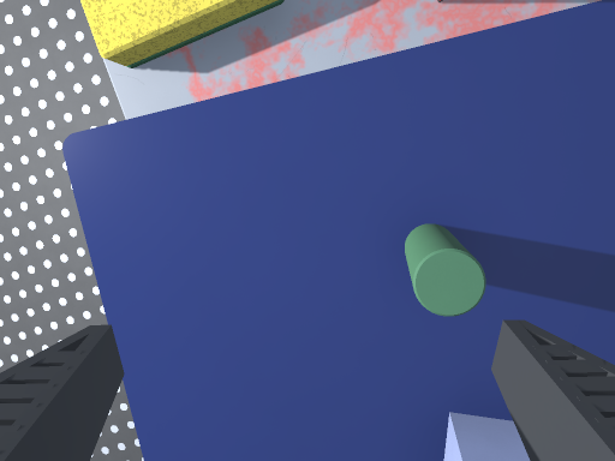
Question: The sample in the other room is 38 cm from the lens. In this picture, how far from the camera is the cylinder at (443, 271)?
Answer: The camera is 19 cm from the cylinder at (443, 271).

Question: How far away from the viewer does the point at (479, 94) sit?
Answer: Looks like 25 cm.

